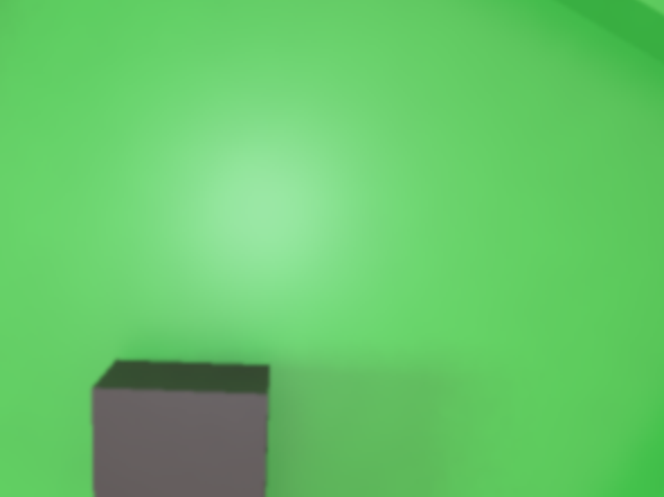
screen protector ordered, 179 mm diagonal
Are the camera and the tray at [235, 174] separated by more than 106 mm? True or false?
true
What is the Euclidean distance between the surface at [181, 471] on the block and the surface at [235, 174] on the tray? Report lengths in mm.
67
